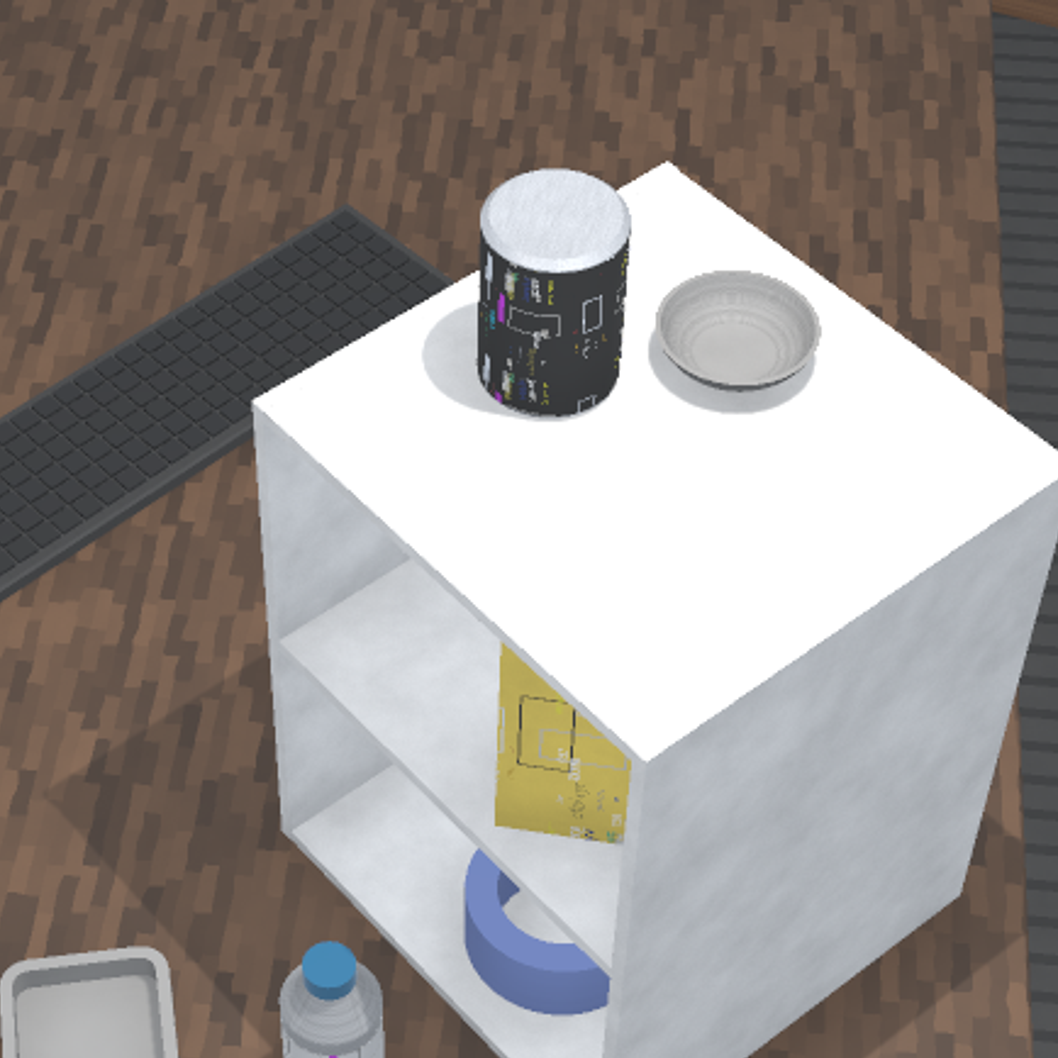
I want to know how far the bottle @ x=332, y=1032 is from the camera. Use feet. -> I'd say 4.9 feet.
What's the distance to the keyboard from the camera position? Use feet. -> It's roughly 6.3 feet from the lens.
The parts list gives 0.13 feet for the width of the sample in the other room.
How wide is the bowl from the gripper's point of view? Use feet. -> Close to 0.3 feet.
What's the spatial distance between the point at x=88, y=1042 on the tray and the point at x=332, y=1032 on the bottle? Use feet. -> It's about 0.6 feet.
